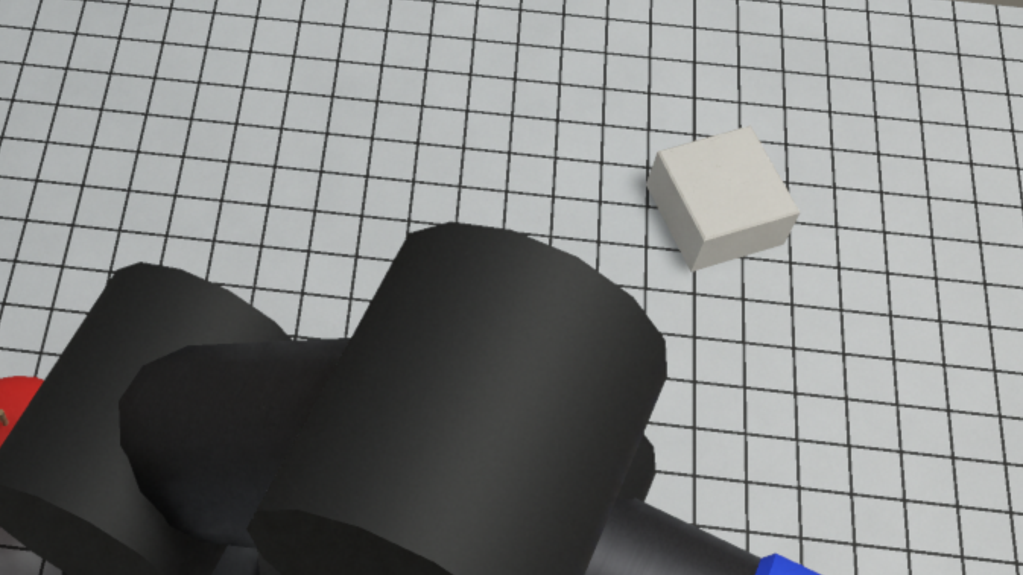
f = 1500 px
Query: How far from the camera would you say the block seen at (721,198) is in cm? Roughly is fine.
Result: 67 centimetres
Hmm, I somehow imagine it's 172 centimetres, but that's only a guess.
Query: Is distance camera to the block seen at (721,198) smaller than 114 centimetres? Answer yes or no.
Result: Yes
